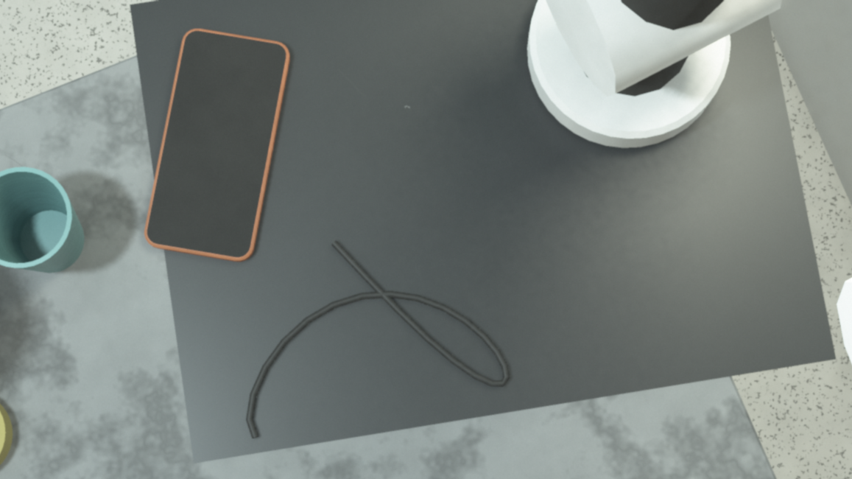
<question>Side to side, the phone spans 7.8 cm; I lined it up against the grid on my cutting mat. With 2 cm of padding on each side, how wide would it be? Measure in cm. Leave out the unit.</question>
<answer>11.8</answer>
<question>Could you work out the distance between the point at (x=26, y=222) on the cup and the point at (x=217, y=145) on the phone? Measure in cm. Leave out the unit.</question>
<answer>14.6</answer>
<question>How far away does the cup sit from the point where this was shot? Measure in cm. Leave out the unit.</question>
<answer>114.8</answer>
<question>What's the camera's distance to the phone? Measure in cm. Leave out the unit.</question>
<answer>115.3</answer>
